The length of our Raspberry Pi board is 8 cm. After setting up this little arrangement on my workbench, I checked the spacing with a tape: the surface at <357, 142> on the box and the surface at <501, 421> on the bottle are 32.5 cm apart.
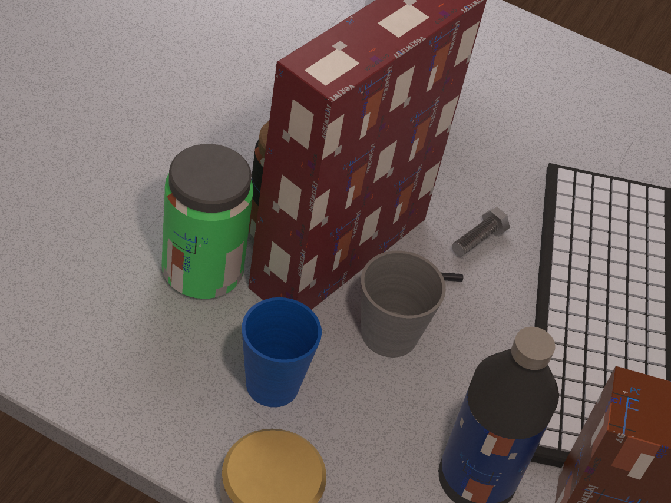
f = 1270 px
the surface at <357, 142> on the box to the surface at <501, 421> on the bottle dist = 32.5 cm.
